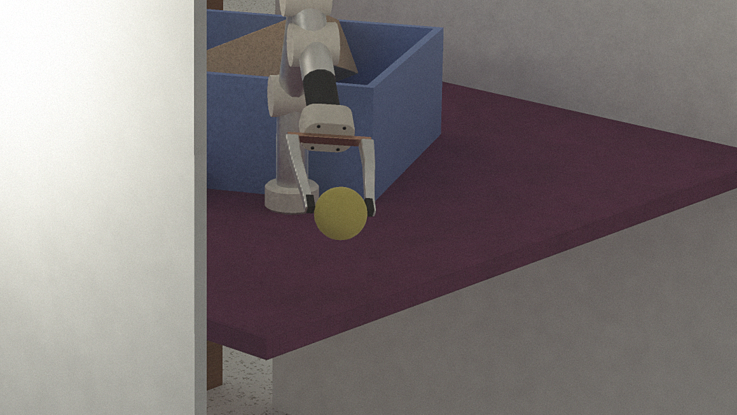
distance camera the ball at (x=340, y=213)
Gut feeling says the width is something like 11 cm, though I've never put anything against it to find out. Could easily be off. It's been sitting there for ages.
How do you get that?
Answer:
Real size ≈ 6.5 cm
Edges: (314, 213), (366, 213)
Size in the image = 366 − 314 = 52 px
Focal length ≈ 2490 px
Depth = focal length × real size ÷ size in the image = 2490 × 6.5 ÷ 52 = 311.2 cm
